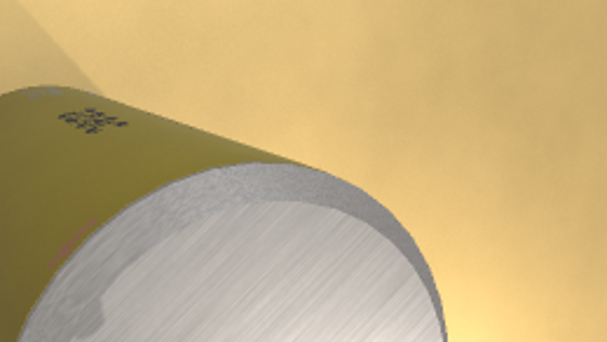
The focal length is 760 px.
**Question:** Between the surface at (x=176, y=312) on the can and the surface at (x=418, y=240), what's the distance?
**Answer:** From the surface at (x=176, y=312) on the can to the surface at (x=418, y=240) it is 190 mm.

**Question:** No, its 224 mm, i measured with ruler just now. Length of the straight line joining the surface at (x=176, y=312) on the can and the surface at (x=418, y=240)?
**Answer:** The straight-line distance between the surface at (x=176, y=312) on the can and the surface at (x=418, y=240) is 224 mm.

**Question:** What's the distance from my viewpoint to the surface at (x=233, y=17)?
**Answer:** The camera sees the surface at (x=233, y=17) at a depth of 261 mm.

